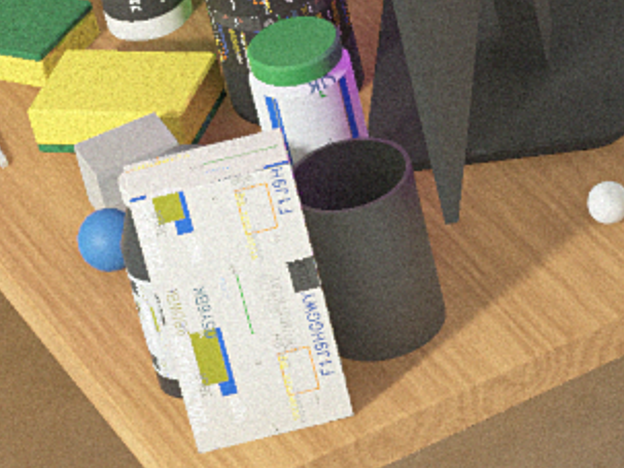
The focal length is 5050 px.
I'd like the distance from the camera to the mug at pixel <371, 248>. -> Maybe 2.96 meters.
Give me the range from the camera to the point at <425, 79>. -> I'd estimate 2.89 meters.
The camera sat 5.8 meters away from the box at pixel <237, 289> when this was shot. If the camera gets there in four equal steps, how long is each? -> It works out to 1.45 meters.
